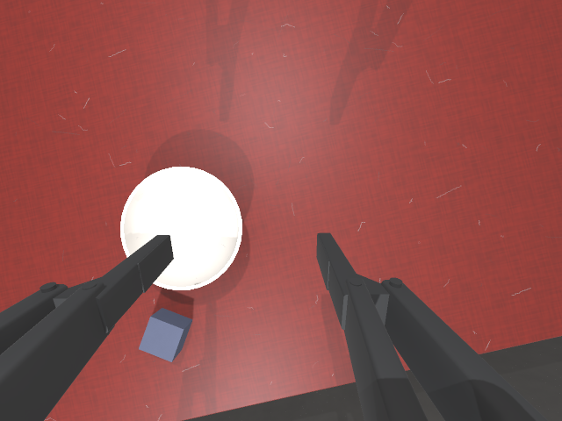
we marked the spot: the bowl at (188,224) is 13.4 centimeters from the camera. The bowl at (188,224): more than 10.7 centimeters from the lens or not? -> Yes.
